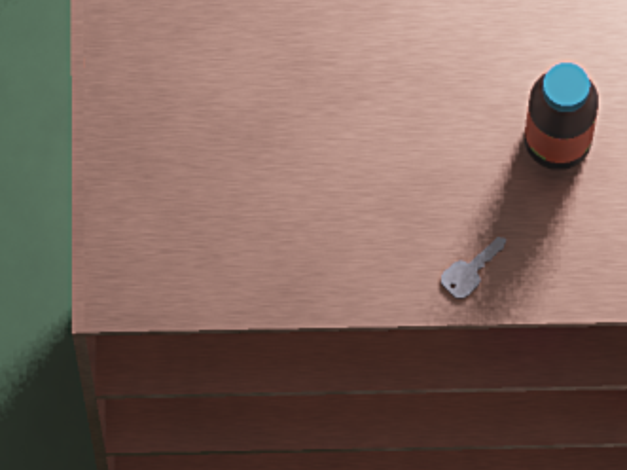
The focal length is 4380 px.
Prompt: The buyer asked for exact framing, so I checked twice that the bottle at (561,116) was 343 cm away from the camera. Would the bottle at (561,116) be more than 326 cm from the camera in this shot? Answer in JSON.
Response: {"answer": true}

